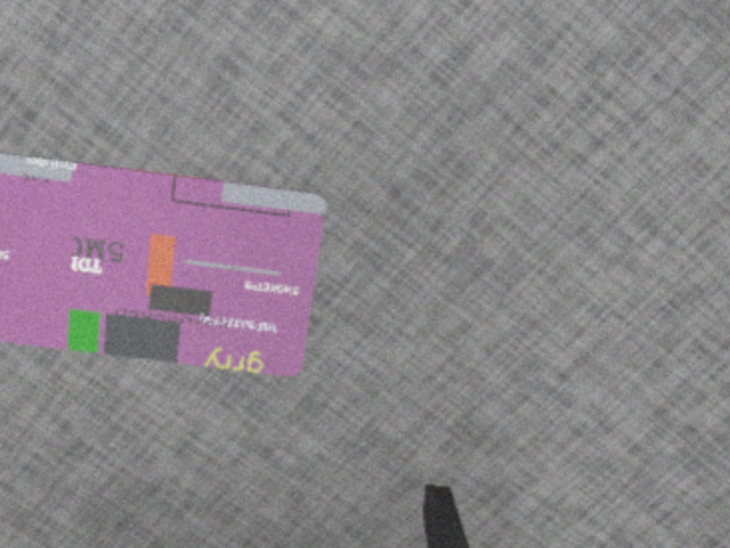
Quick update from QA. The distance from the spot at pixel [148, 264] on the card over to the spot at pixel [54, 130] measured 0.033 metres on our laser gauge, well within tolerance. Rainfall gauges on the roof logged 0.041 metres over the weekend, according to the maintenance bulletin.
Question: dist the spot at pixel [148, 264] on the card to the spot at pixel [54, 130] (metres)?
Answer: 0.033 metres

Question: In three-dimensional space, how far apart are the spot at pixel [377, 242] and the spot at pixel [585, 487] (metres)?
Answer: 0.077 metres

